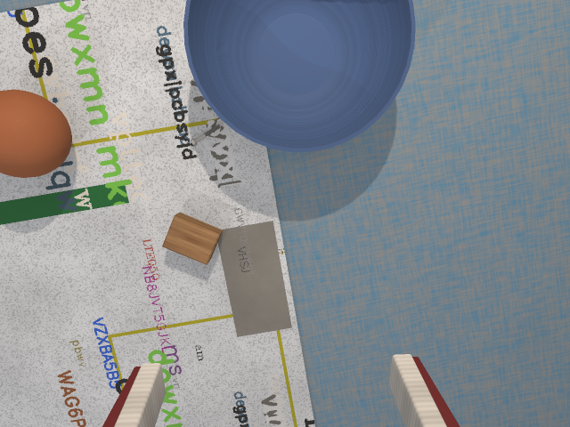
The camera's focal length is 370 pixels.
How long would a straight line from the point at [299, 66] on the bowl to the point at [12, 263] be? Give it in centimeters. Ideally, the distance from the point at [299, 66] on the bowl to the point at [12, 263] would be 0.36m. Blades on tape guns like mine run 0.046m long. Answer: 33
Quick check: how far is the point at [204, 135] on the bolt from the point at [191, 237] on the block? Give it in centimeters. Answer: 9.3
